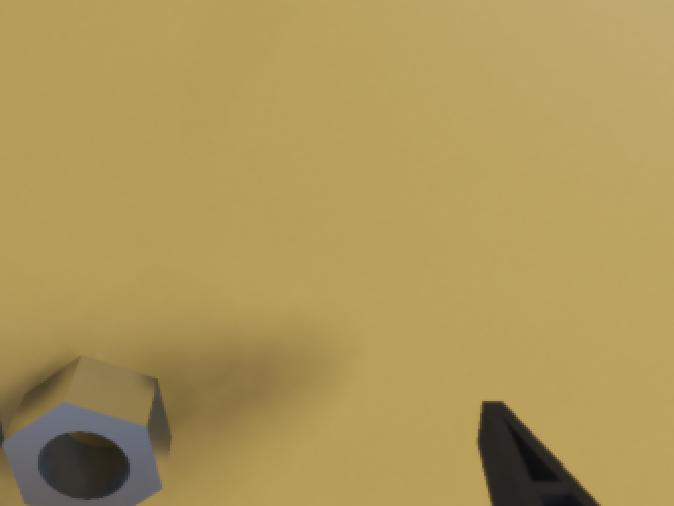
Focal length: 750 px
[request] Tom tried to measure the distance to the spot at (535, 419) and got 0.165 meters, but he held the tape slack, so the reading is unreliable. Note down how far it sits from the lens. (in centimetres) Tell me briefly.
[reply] Approximately 15.5 cm.
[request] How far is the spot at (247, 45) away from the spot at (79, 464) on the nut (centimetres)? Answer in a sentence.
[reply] My estimate is 8.7 cm.
